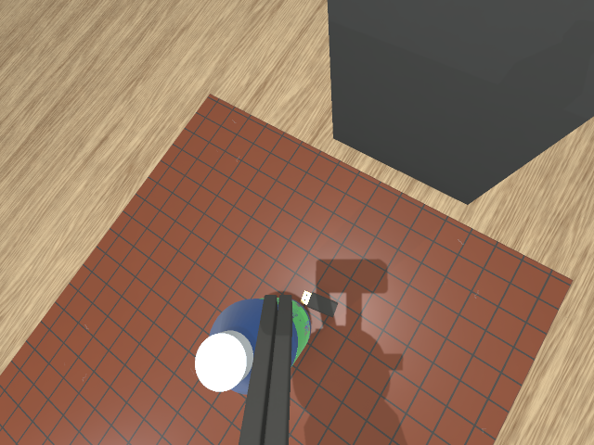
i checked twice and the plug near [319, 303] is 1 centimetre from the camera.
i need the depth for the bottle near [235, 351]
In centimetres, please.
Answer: 16.1 centimetres
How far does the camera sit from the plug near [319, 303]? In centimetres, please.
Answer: Roughly 33.1 centimetres. The 1 centimetre figure must have the wrong number or unit.
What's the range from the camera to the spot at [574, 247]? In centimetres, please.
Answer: 91.3 centimetres
